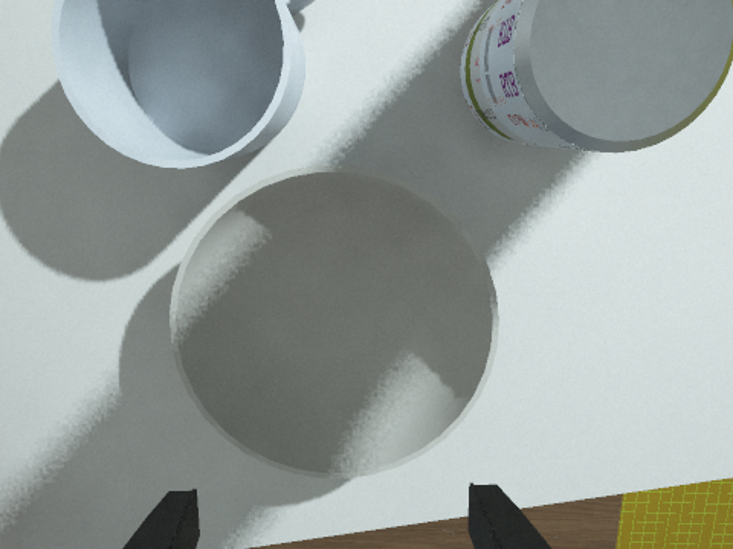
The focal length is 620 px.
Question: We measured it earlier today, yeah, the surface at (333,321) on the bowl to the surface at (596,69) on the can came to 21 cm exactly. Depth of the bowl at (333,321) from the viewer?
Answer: Relative to the camera, the bowl at (333,321) sits at a depth of 38.3 cm.

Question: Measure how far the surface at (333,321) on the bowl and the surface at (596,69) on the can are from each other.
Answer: From the surface at (333,321) on the bowl to the surface at (596,69) on the can it is 21 cm.

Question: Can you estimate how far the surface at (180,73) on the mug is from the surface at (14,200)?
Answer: A string stretched from the surface at (180,73) on the mug to the surface at (14,200) would measure 13 cm.

